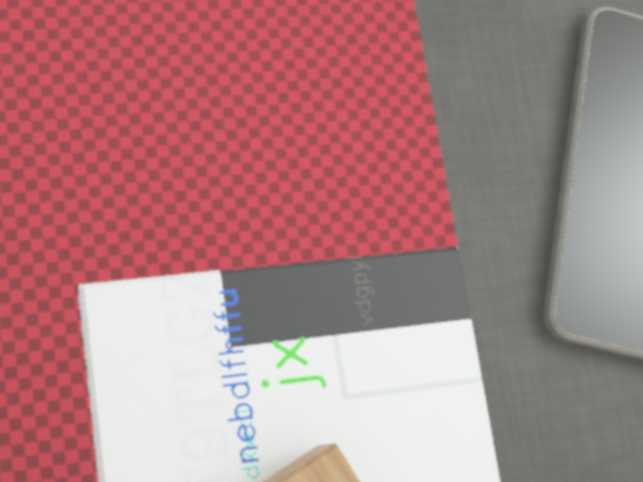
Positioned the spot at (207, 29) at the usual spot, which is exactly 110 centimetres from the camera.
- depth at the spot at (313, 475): 30.2 centimetres
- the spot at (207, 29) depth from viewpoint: 110 centimetres
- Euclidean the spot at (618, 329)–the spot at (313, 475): 13 centimetres
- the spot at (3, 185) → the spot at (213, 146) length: 22.6 centimetres
